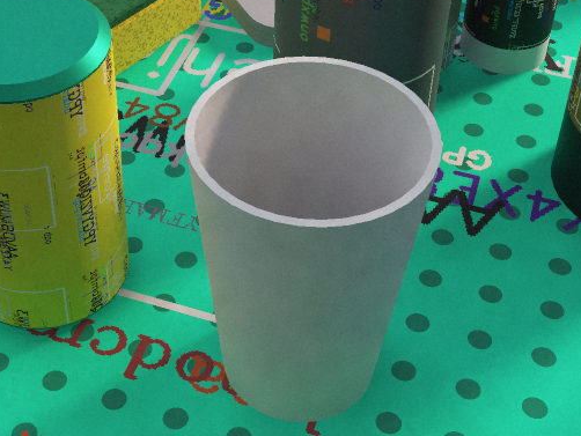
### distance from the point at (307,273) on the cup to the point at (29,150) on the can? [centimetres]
10

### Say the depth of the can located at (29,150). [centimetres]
38

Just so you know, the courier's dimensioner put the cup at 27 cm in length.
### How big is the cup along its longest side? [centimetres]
27

